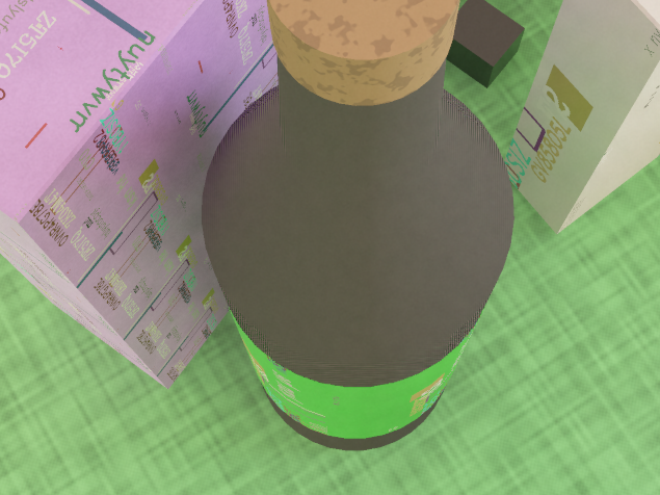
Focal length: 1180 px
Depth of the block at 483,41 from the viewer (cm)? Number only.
47.7
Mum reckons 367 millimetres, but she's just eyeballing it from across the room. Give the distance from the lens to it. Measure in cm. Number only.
47.7
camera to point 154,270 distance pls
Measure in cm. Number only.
35.3
